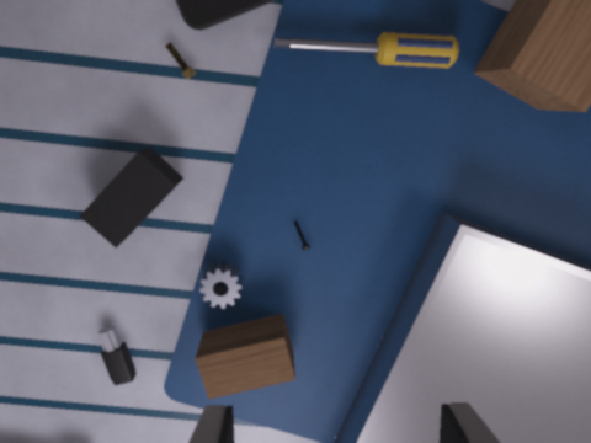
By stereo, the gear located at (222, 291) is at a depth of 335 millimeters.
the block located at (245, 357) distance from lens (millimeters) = 318
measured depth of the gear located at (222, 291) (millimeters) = 335
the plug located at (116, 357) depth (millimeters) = 343
